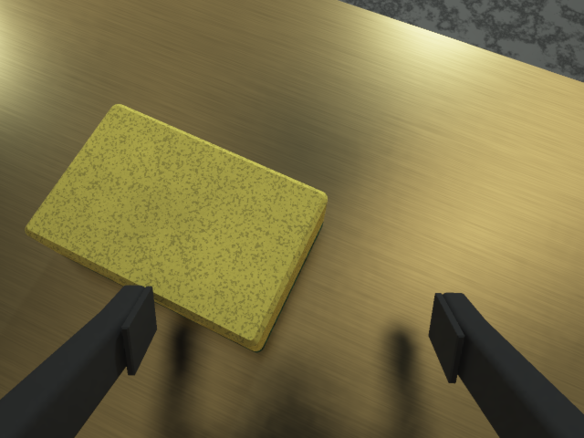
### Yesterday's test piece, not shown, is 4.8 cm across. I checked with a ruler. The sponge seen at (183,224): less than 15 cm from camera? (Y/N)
N

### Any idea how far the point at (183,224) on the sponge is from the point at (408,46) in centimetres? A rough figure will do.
16 cm

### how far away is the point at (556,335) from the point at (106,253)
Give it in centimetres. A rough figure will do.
19 cm

